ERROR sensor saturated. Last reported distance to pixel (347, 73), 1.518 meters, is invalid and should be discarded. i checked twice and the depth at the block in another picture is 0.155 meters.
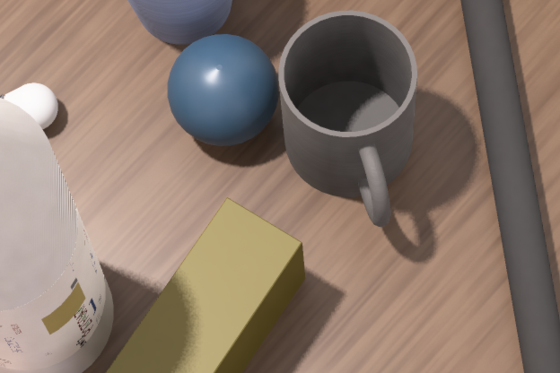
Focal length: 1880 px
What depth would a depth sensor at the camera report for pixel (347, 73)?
1.14 meters.
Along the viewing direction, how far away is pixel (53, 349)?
1.033 meters.
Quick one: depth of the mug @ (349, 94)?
1.147 meters.
